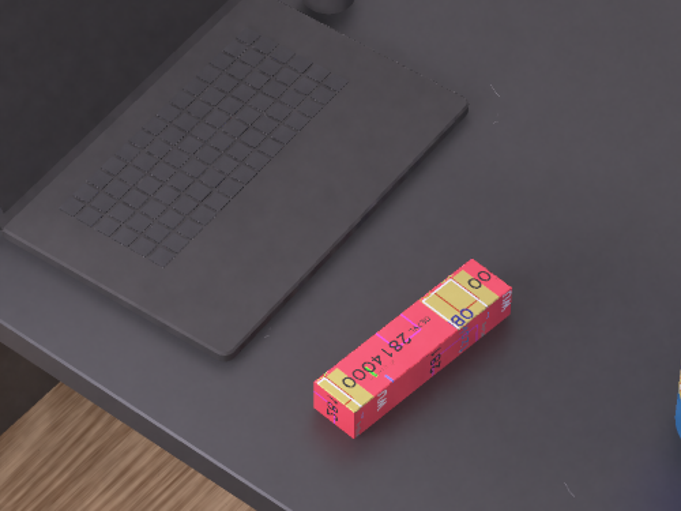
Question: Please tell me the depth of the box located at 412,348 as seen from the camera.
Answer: The box located at 412,348 sits about 2.9 meters away.

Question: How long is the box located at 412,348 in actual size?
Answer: 0.19 meters end to end.

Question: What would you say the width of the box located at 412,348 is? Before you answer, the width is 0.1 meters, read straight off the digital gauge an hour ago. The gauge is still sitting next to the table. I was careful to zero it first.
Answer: No need to estimate: it's 0.1 meters.

